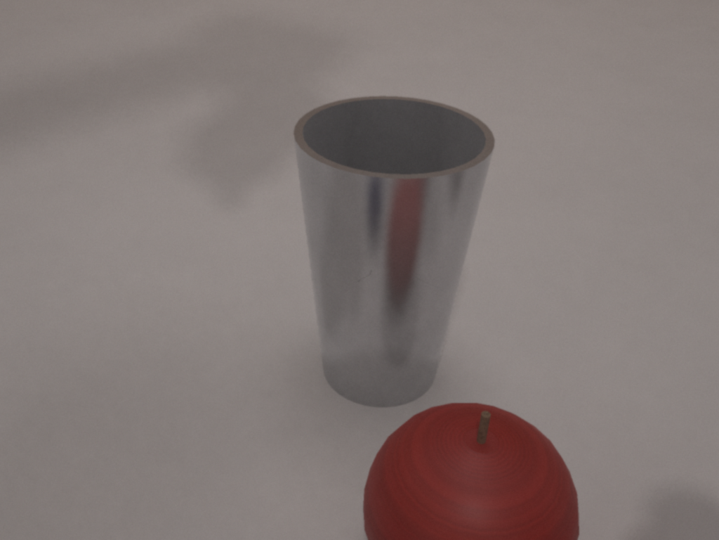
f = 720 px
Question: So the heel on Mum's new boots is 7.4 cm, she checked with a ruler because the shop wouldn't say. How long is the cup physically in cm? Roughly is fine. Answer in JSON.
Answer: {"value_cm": 12}

